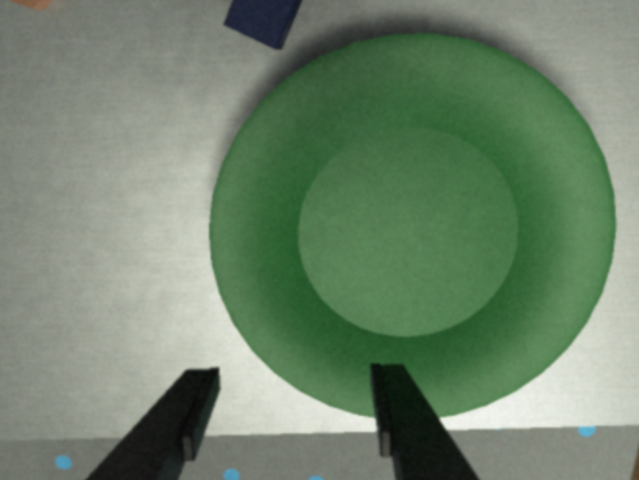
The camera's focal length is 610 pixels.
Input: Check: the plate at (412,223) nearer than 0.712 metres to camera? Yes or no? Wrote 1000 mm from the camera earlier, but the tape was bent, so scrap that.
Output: Yes
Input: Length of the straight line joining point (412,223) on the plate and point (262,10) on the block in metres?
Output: 0.106 metres
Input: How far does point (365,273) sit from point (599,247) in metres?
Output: 0.098 metres
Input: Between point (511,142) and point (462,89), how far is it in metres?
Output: 0.03 metres
